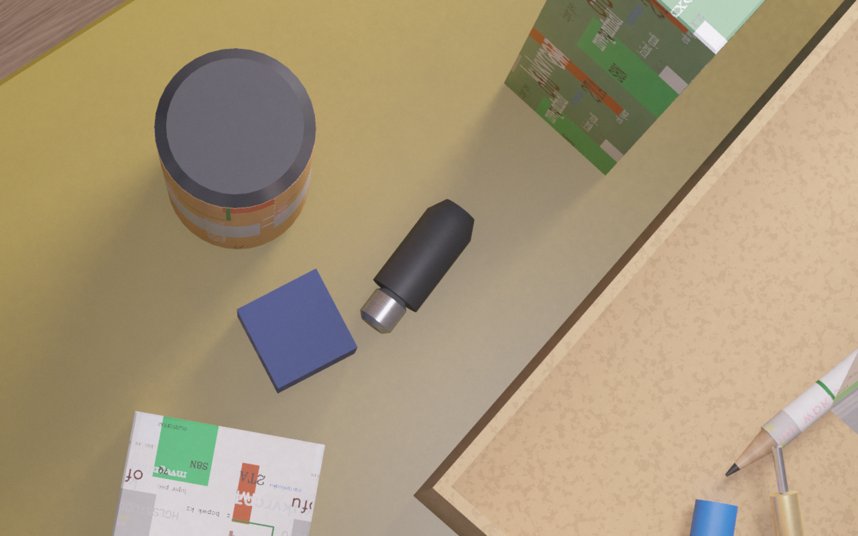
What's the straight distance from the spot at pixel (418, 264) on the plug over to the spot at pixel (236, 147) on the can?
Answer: 0.134 m
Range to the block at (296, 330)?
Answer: 1.03 m
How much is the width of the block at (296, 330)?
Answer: 0.033 m
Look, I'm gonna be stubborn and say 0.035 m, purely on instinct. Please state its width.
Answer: 0.033 m
